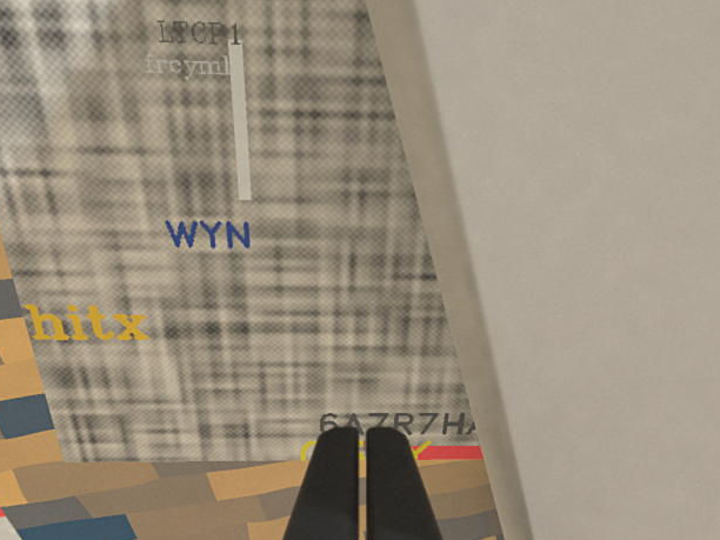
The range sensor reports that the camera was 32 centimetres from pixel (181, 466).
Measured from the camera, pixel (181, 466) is 32 centimetres away.
